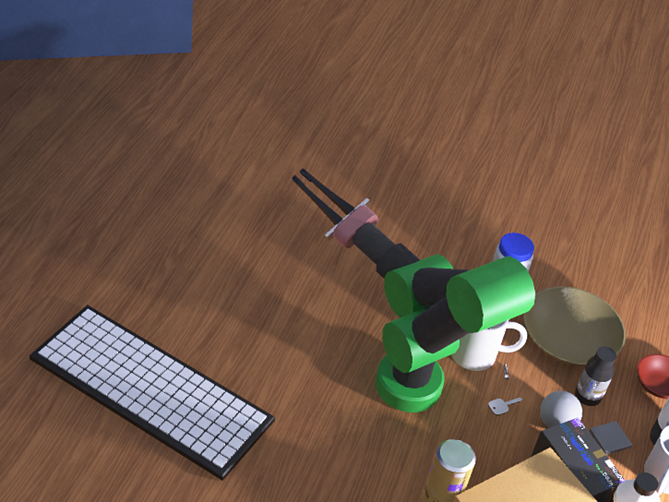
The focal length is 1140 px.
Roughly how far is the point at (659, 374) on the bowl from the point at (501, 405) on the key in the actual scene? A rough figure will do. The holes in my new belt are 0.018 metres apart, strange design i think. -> Around 0.3 metres
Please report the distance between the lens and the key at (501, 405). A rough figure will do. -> Around 1.8 metres
